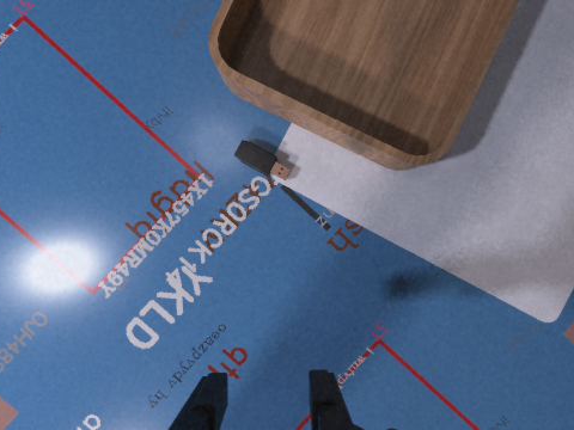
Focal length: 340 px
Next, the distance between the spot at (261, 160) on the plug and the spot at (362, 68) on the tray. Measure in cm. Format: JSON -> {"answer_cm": 9.7}
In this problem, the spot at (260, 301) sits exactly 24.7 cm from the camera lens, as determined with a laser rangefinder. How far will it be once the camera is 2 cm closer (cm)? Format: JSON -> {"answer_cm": 22.7}
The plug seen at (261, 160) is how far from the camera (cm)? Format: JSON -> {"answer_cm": 23.4}
